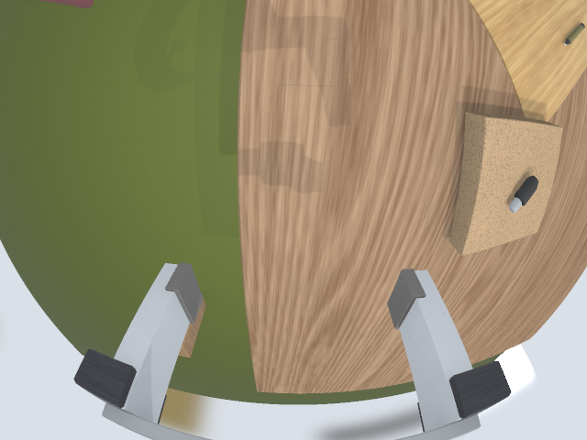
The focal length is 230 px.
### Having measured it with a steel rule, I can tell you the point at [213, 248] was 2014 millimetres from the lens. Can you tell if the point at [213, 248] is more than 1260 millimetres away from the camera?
Yes

